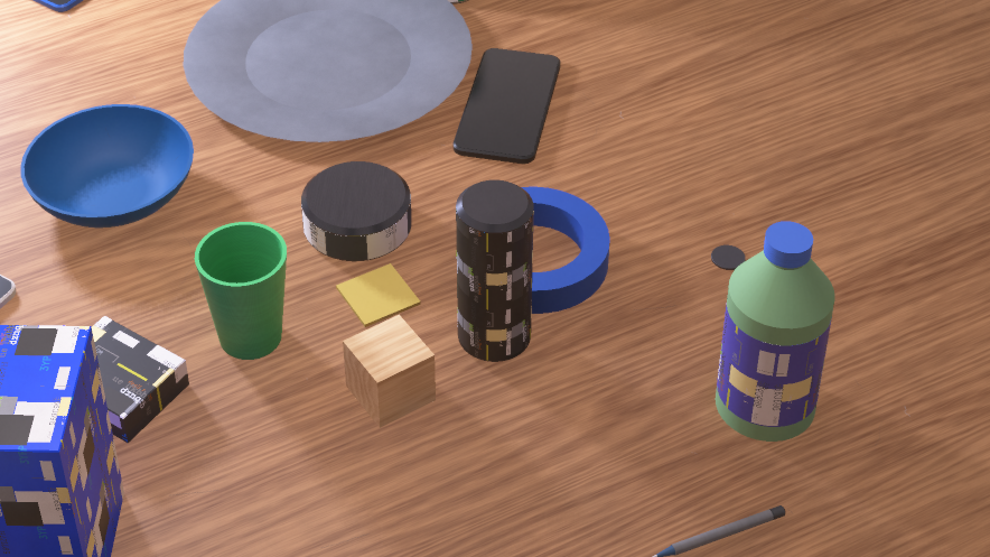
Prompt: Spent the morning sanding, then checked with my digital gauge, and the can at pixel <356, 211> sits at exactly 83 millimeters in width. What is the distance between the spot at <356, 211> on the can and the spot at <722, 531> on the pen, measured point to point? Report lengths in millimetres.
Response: 370 millimeters

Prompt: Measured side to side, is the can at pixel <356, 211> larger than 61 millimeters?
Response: Yes

